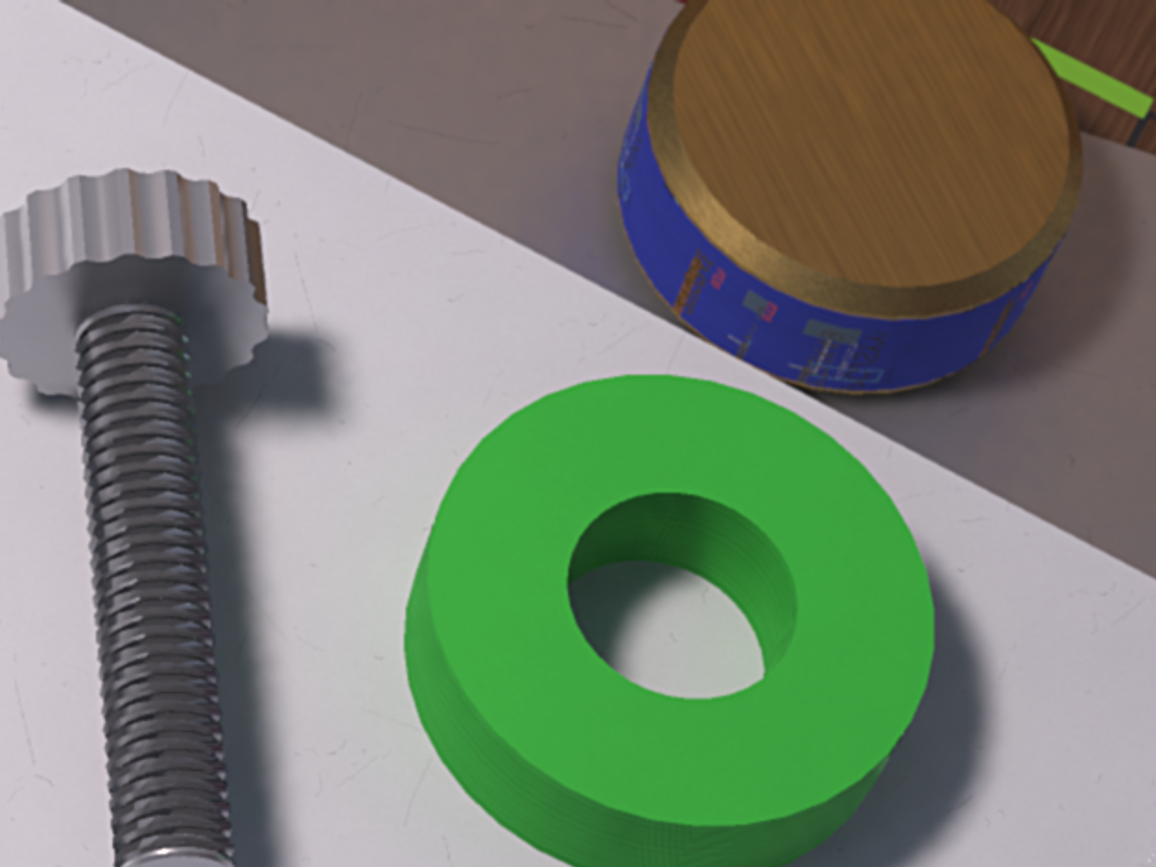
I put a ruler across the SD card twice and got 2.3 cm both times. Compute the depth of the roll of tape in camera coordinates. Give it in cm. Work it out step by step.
Physical size ~ 6.9 cm
Opposite edges: (436, 516), (894, 745)
Size in the image = sqrt((894 - 436)**2 + (745 - 516)**2) = 512 px
Focal length ~ 4490 px
Depth = focal length * physical size / size in the image = 4490 * 6.9 / 512 = 60.5 cm
